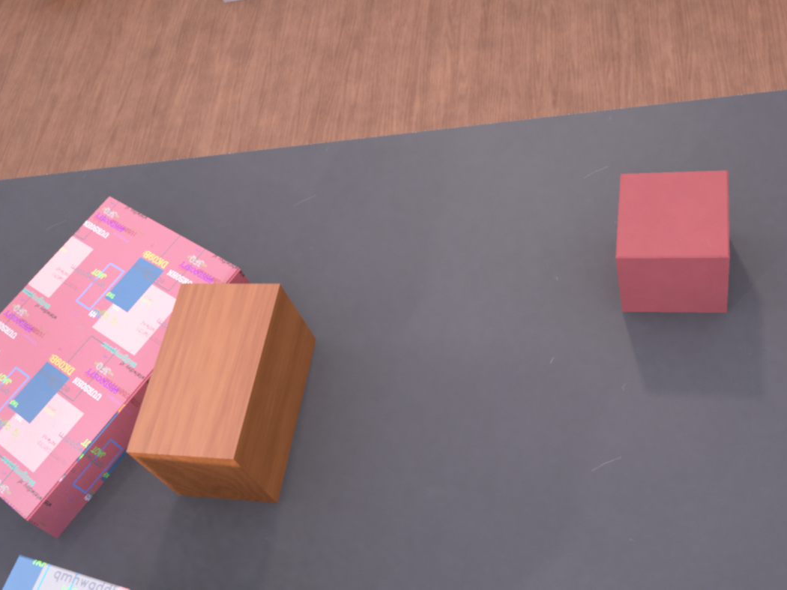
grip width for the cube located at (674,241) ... 51 millimetres
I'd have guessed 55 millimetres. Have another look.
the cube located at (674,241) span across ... 51 millimetres
